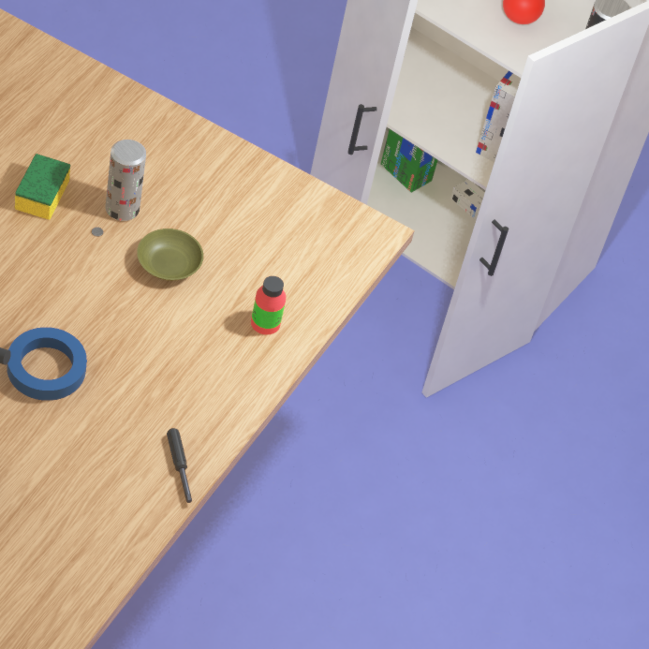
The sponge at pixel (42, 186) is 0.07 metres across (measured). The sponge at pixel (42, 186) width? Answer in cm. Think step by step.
Actual size ≈ 7.0 cm (given)
There's nothing to calculate: the width is 7.0 cm.
